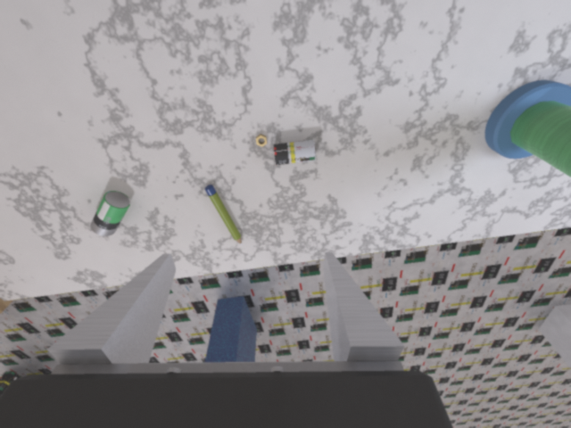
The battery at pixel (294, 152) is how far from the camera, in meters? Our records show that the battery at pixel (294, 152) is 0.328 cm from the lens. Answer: Roughly 0.328 m. The 0.328 cm figure must have the wrong number or unit.
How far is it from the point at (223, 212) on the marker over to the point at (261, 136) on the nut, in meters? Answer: Roughly 0.126 m in a straight line.
